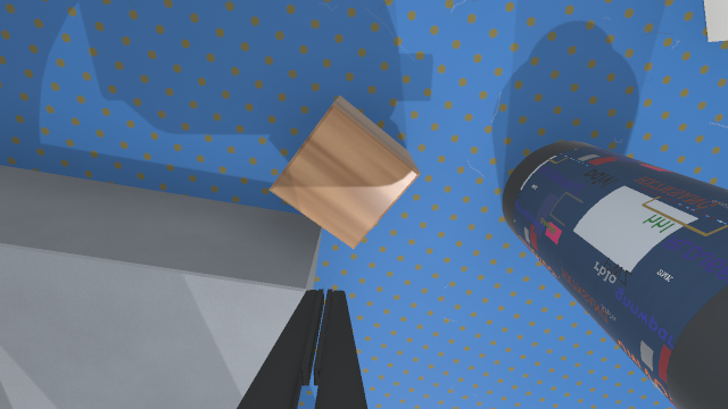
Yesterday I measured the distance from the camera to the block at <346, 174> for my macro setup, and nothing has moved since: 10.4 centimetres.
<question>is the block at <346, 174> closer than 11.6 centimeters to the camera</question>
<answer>yes</answer>
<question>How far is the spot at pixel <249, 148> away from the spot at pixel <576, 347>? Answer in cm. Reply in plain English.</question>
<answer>Straight line: 17.9 centimeters.</answer>
